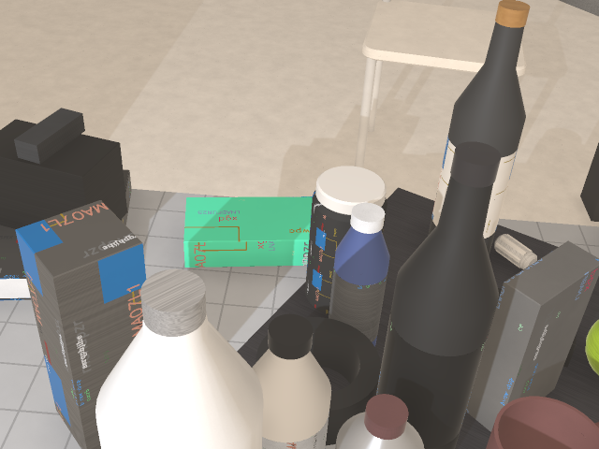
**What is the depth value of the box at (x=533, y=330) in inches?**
22.9 inches

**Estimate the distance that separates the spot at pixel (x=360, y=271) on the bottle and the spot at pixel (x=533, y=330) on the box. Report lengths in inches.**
6.3 inches

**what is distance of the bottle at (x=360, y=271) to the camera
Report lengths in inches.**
26.2 inches

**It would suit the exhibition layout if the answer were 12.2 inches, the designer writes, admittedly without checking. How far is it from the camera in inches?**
26.2 inches

